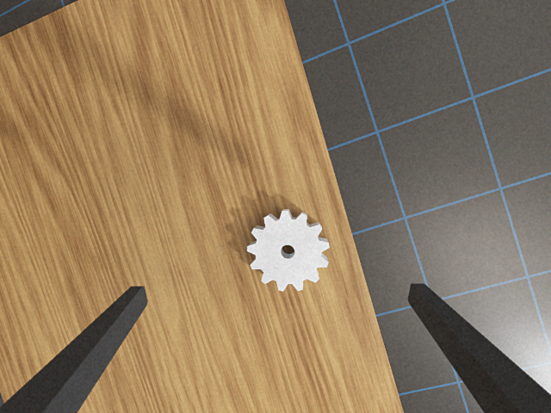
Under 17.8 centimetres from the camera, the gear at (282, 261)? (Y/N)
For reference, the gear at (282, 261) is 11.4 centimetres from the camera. Y.
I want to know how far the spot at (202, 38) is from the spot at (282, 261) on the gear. 10.7 centimetres.
